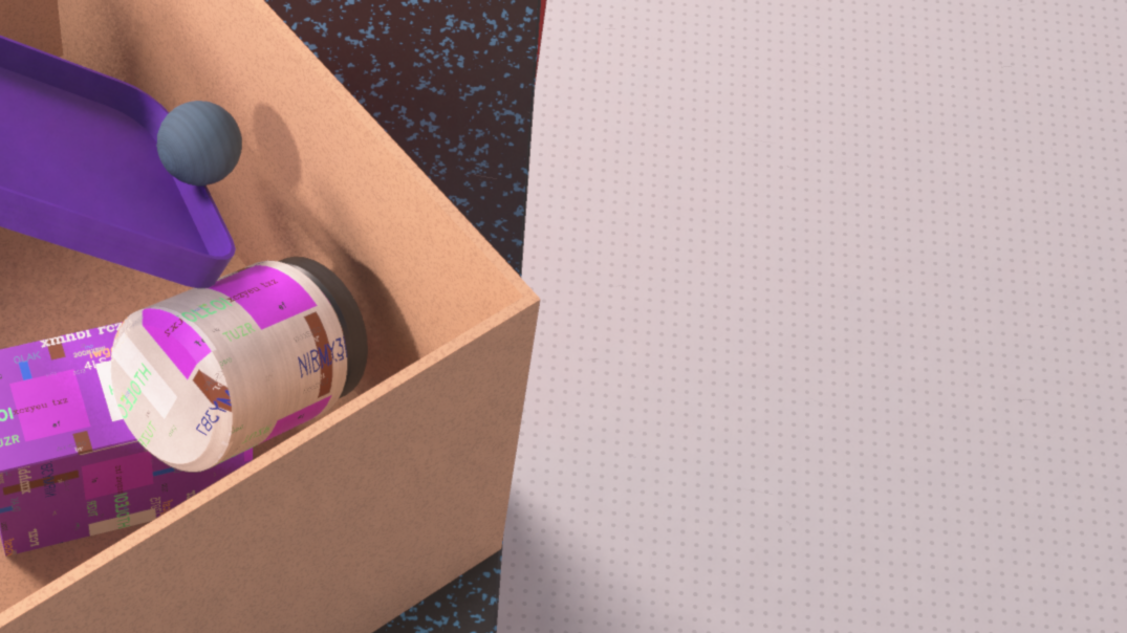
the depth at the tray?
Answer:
115 centimetres, roughly.
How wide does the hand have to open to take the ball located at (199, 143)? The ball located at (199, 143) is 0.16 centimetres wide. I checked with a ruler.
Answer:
It looks closer to 3.9 centimetres, so I'd double-check that 0.16 centimetres.
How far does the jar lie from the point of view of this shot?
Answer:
Somewhere near 111.5 centimetres.
